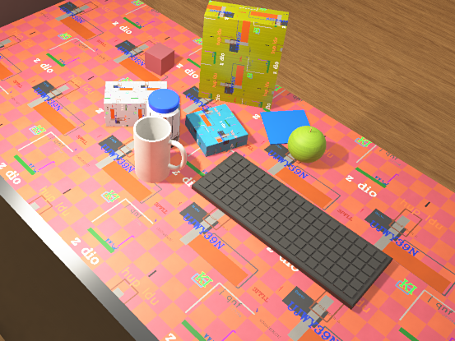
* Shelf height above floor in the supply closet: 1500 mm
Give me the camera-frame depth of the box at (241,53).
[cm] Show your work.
Actual size ≈ 16.4 cm
Edges: (202, 47), (280, 60)
Apparent size = sqrt((280 - 202)^2 + (60 - 47)^2) = 79 px
Focal length ≈ 560 px
Distance from the camera = focal length * actual size / apparent size = 560 * 16.4 / 79 = 116.3 cm
